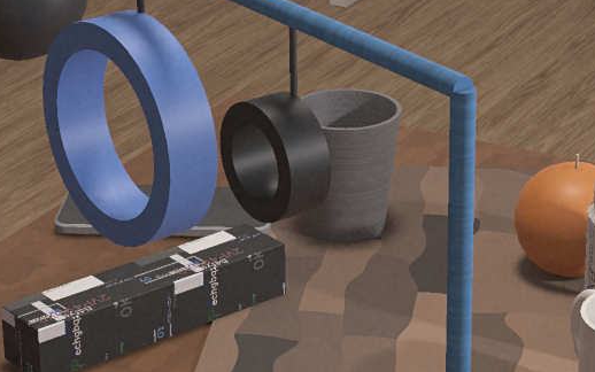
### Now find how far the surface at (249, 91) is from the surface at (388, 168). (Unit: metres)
2.28

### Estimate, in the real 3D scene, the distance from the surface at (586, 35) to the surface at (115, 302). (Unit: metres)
2.78

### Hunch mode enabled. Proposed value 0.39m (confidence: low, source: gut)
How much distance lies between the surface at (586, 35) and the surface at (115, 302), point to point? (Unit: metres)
2.78

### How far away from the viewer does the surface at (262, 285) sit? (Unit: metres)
1.41

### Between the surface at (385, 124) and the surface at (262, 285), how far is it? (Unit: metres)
0.15

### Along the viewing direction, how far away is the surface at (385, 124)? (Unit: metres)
1.46

